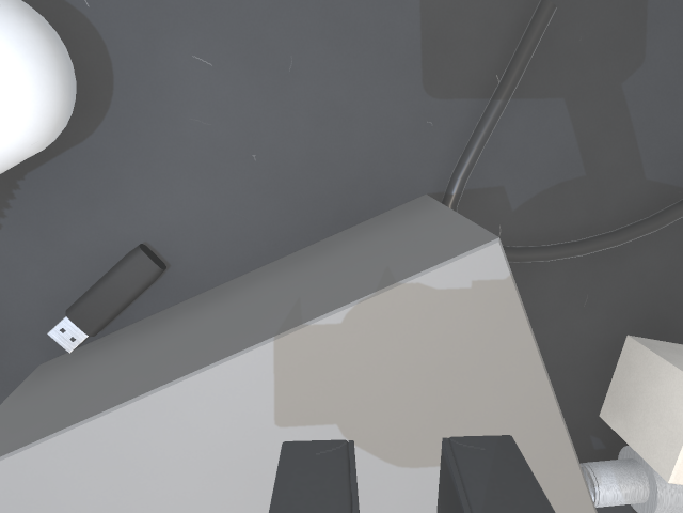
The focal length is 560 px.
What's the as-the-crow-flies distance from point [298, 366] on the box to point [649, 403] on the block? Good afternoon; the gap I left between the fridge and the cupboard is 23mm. 168mm
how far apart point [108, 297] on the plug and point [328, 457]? 172mm
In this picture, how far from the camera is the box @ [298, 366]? 155mm
